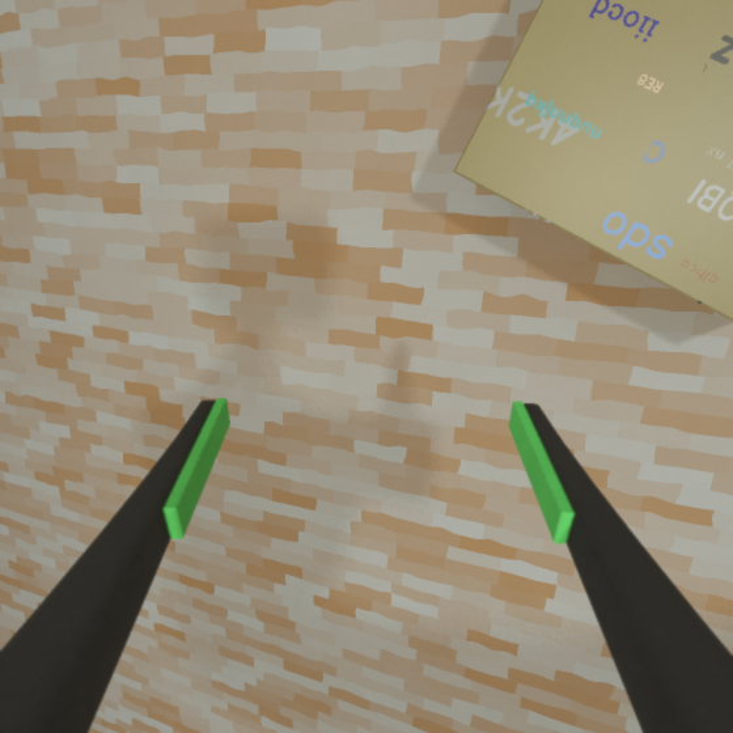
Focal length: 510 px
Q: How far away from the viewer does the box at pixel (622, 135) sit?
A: 16.6 cm
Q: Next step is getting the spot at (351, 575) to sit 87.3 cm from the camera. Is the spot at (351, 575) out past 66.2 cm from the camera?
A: no
